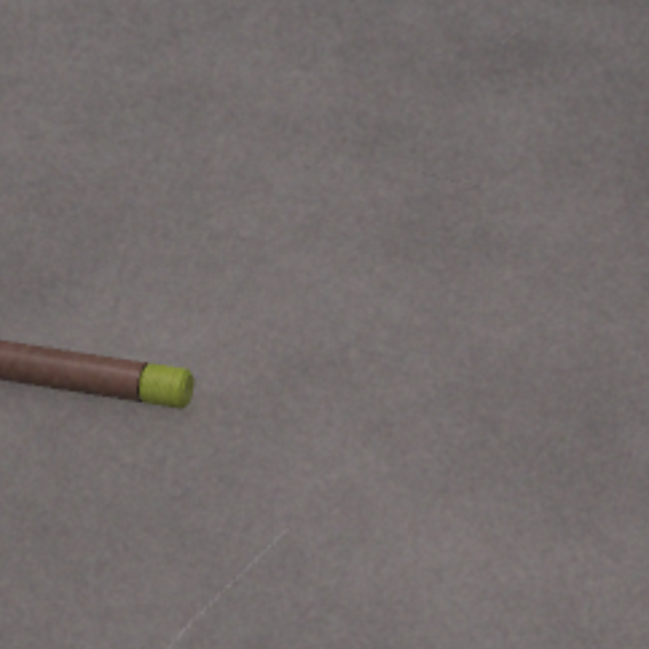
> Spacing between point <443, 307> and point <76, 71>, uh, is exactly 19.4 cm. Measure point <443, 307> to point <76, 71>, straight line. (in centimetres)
19.4 cm
